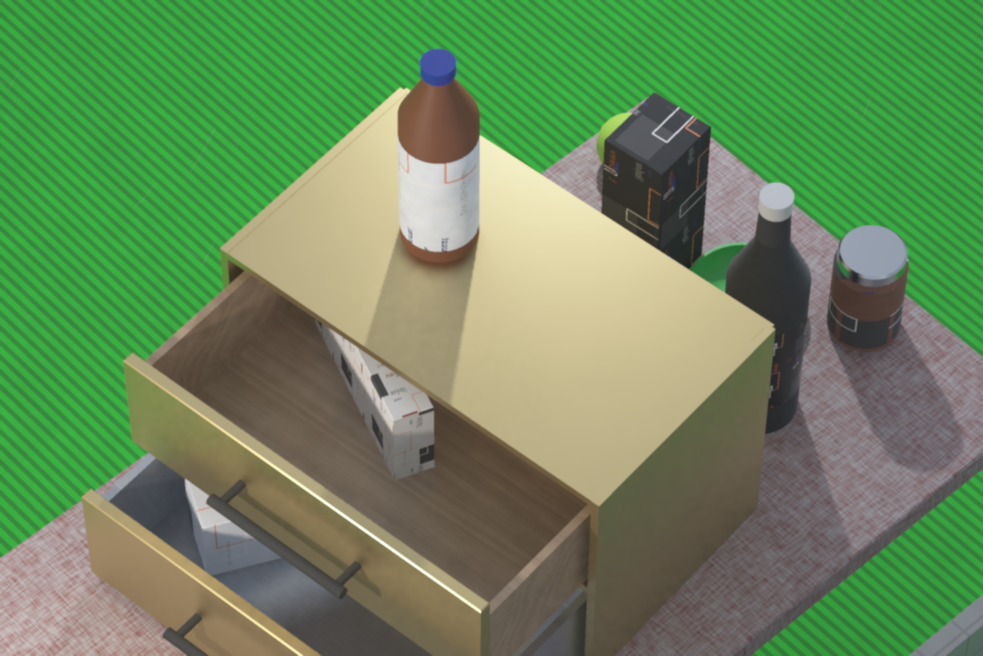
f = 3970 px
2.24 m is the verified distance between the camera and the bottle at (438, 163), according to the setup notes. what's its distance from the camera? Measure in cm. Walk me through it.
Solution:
Distance ~ 224.0 cm (from the question)
There's nothing to calculate: the depth is 224.0 cm.
